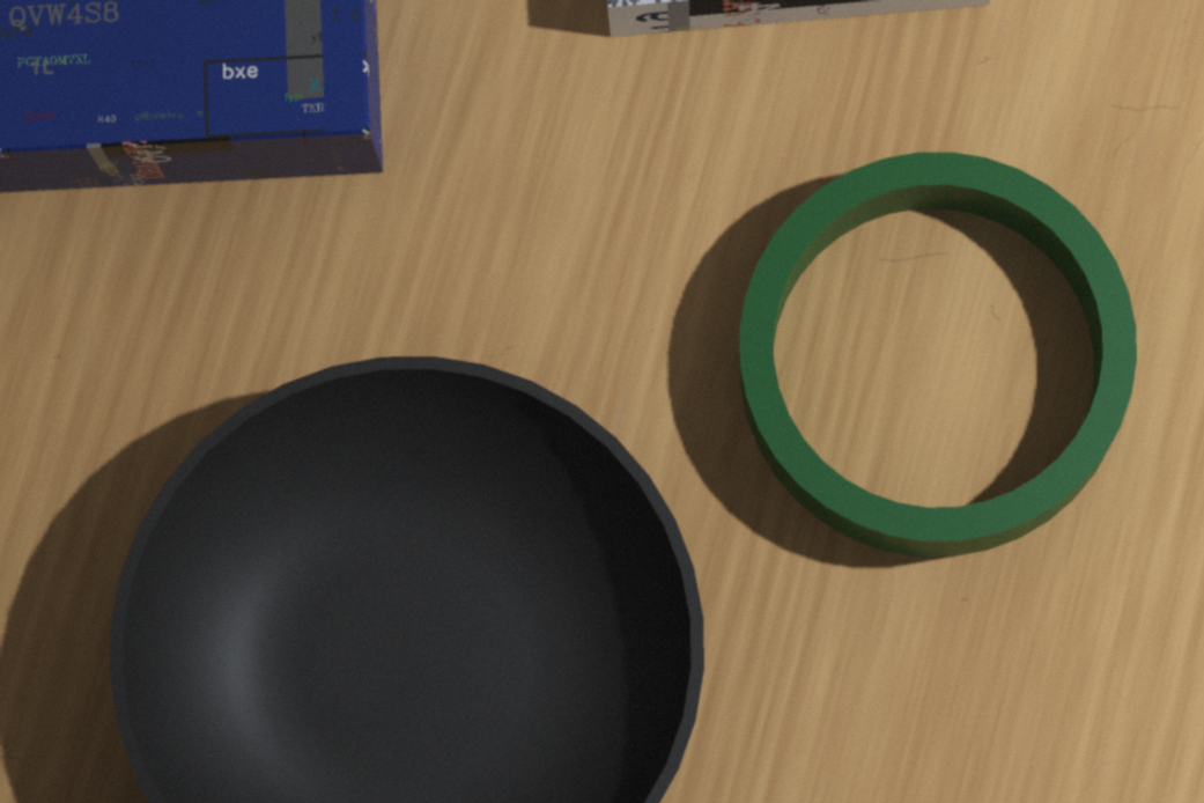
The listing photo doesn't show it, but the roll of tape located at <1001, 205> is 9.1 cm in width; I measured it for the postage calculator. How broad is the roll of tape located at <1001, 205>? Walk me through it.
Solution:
Actual span = 9.1 cm (given)
There's nothing to calculate: the width is 9.1 cm.
